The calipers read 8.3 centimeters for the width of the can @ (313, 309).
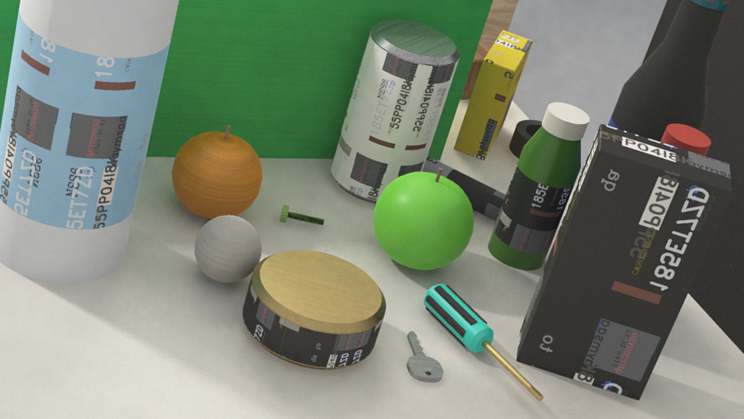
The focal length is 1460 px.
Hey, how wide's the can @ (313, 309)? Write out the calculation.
Actual size = 8.3 cm (as stated)
So the width is 8.3 cm.
